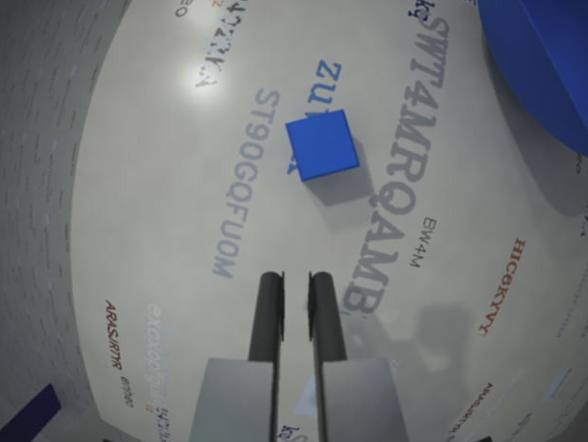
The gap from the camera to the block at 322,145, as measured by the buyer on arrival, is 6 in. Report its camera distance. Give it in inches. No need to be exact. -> 6
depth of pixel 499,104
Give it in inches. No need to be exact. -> 7
